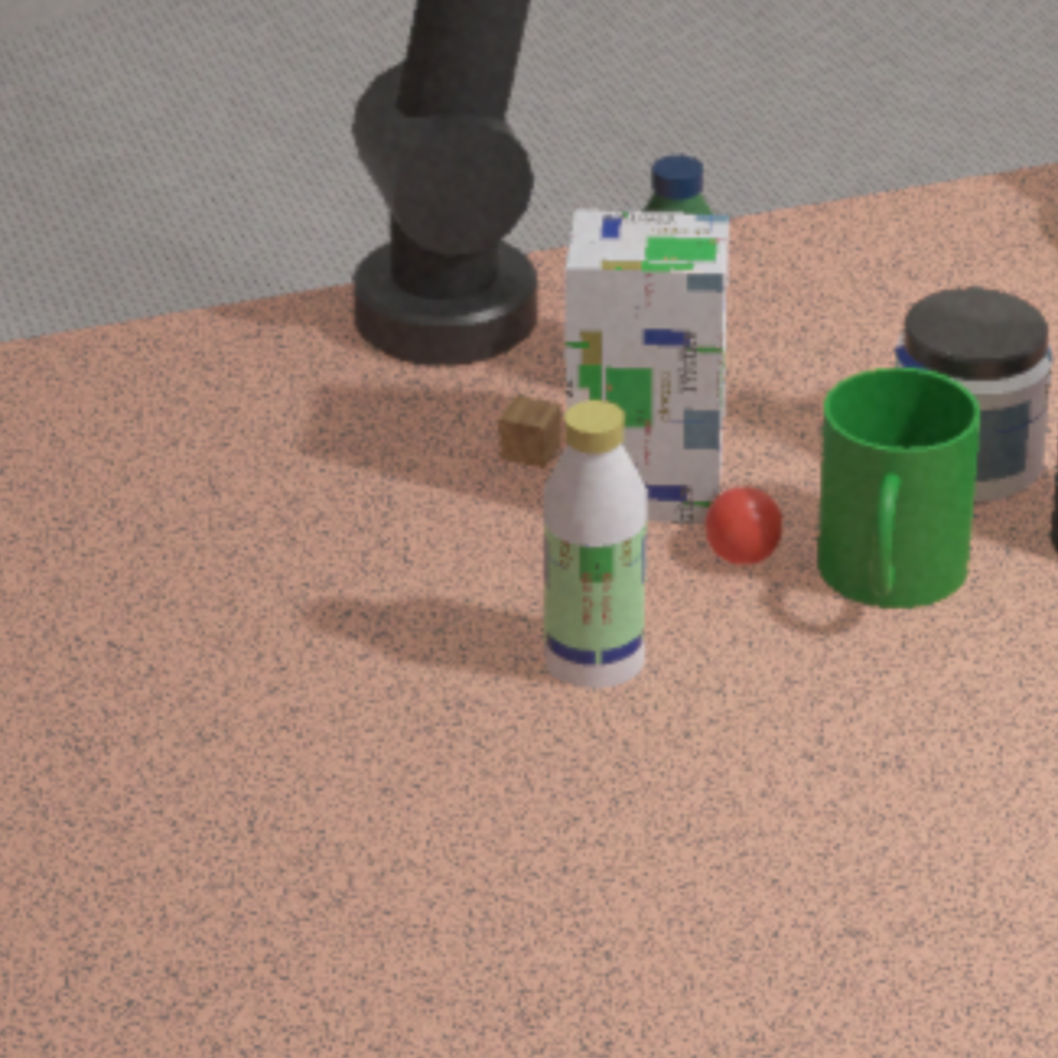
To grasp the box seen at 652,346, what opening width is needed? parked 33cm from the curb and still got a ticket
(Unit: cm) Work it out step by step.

Depth ~ 183.8 cm
Edges: (568, 367), (724, 367)
Apparent size = 724 - 568 = 156 px
Focal length ~ 3350 px
Real size = depth * apparent size / focal length = 183.8 * 156 / 3350 = 8.6 cm
